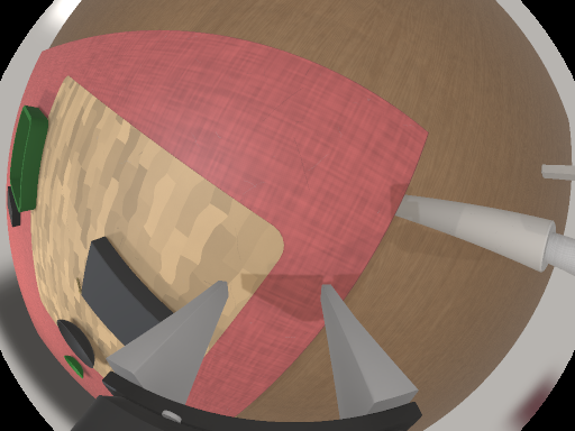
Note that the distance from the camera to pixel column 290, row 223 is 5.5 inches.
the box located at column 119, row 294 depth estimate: 5.1 inches
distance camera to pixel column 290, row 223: 5.5 inches
